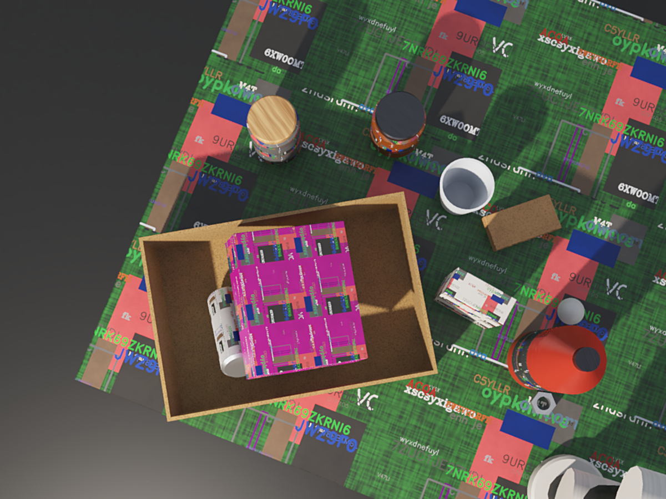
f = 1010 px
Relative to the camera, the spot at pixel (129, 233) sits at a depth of 2.26 m.
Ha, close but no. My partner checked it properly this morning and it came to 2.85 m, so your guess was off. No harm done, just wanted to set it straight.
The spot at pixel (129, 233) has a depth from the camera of 2.85 m.
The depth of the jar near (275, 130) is 1.77 m.
